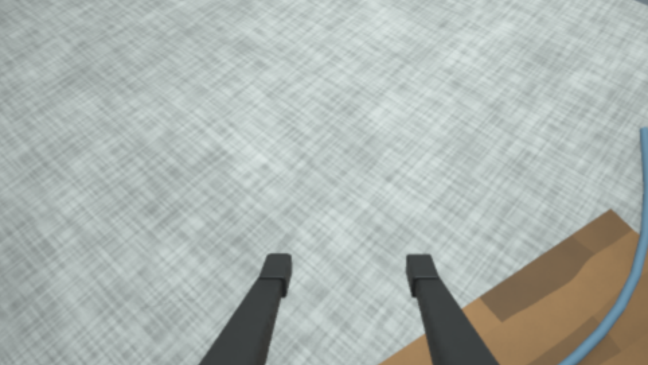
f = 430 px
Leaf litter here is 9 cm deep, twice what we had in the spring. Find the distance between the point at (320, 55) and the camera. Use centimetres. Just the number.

35.8

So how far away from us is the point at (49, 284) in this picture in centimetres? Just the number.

26.8

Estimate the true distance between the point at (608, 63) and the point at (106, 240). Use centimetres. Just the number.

38.8

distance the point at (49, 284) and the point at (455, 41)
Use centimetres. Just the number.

34

